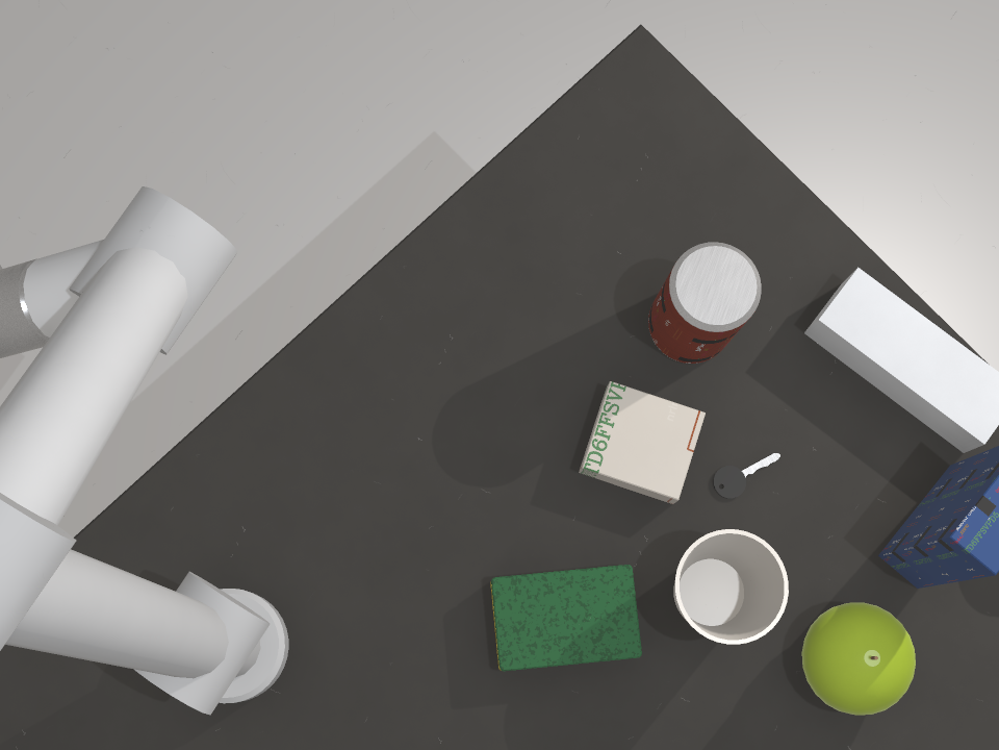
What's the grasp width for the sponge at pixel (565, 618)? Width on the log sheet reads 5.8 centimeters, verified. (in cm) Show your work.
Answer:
Physical size = 5.8 cm (as stated)
So the width is 5.8 cm.
